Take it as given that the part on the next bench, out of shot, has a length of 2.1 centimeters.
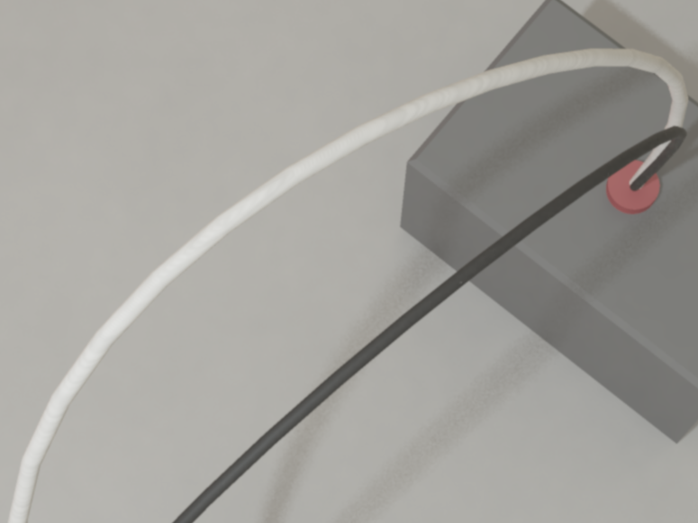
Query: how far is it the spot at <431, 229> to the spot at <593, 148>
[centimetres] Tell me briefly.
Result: About 7.1 cm.
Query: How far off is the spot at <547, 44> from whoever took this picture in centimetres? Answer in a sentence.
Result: I'd estimate 68 cm.
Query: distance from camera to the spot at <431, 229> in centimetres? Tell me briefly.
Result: 71.6 cm.
